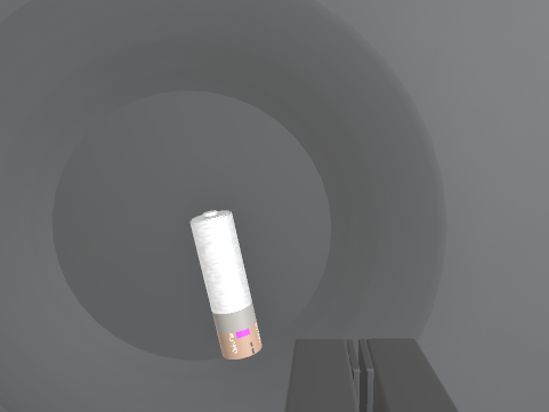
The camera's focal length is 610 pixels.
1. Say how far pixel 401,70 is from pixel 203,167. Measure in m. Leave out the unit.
0.076
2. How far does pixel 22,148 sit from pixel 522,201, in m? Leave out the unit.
0.174
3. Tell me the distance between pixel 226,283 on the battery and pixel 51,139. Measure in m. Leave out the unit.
0.074
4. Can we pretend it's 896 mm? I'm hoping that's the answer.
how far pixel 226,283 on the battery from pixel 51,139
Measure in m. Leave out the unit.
0.074
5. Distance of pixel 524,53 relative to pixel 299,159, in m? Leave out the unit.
0.086
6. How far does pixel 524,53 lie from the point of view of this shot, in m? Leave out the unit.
0.209
